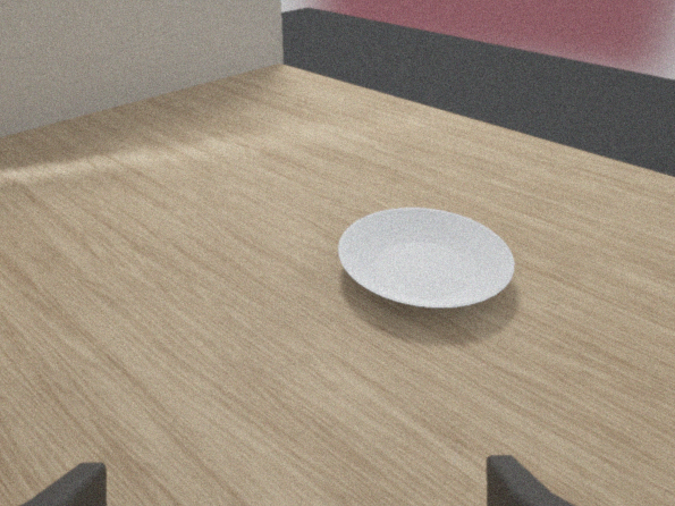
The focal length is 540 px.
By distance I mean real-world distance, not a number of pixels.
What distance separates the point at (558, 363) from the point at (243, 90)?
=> Measured point to point, the point at (558, 363) and the point at (243, 90) are 746 millimeters apart.
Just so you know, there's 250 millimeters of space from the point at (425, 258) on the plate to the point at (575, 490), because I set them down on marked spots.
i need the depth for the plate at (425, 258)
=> The plate at (425, 258) sits 529 millimeters from the camera.
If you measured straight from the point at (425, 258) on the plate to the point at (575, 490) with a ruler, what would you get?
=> The vector from the point at (425, 258) on the plate to the point at (575, 490) has a length of 250 millimeters.
